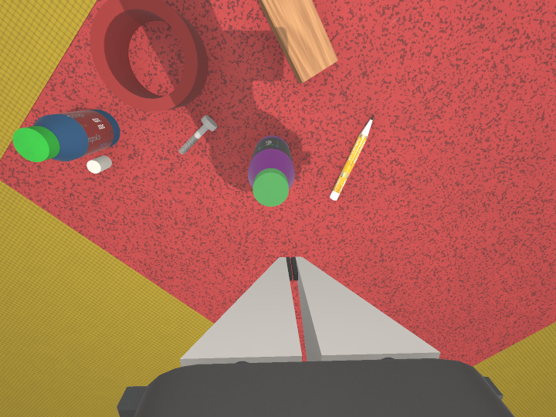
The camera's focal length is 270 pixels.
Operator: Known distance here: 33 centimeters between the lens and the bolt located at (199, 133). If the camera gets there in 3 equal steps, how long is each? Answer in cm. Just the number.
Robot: 11
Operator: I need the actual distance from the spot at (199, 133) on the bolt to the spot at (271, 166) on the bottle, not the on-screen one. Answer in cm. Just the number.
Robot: 13.8
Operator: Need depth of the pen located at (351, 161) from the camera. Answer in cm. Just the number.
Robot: 34.9
